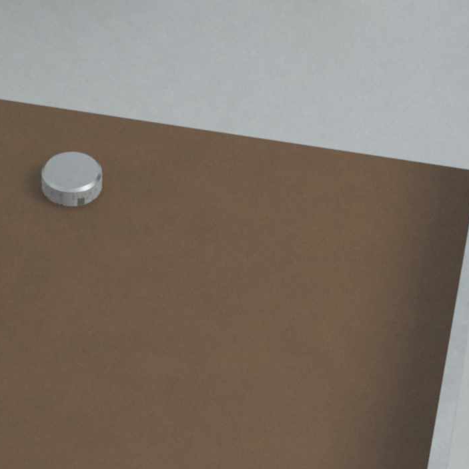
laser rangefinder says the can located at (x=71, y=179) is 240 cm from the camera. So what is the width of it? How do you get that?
Distance from the camera: about 240.0 cm, as given
Endpoints: (42, 179), (101, 179)
Span in pixels = 101 - 42 = 59 px
Focal length: about 2390 px
Actual span = distance from the camera * span in pixels / focal length = 240.0 * 59 / 2390 = 5.9 cm
